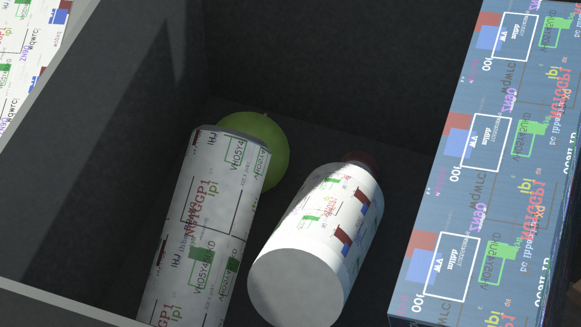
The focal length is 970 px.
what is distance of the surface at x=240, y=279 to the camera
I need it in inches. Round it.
26 in.
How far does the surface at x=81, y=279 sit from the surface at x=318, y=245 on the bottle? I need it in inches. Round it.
6 in.
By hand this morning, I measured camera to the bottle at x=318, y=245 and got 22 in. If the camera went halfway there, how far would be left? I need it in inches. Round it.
11 in.
